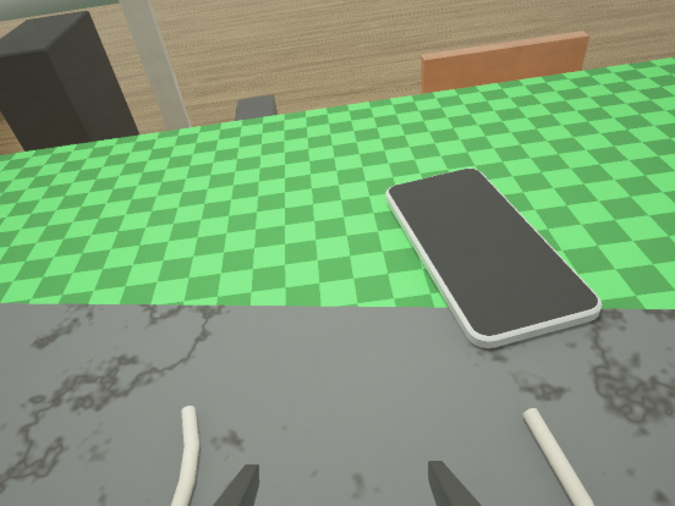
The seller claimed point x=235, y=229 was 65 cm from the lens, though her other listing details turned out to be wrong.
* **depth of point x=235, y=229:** 32.6 cm
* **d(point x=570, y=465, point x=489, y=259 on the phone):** 11.2 cm
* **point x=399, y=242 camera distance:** 29.8 cm
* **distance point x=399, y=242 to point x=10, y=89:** 117.5 cm
